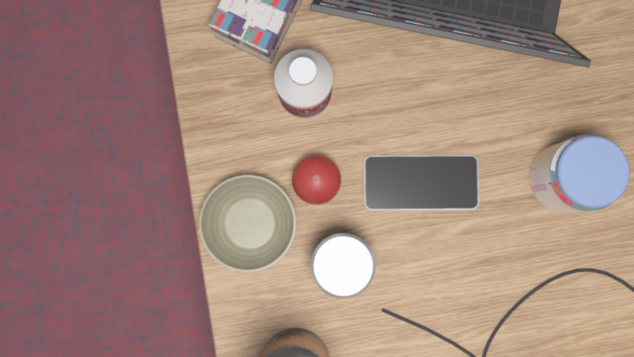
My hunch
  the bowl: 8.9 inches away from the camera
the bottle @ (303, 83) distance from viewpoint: 33.7 inches.
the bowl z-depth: 38.6 inches.
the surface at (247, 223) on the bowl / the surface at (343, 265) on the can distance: 6.5 inches.
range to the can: 34.3 inches.
